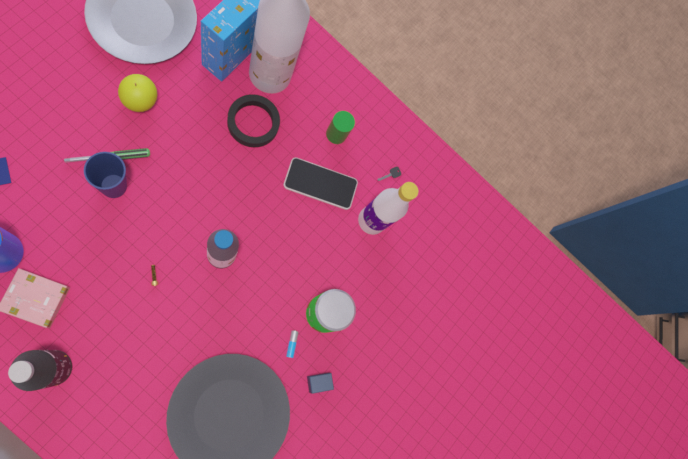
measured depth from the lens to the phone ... 117 centimeters
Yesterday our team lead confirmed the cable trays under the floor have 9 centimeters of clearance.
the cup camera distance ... 107.2 centimeters
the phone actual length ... 14.2 centimeters
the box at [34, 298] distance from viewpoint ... 99.2 centimeters
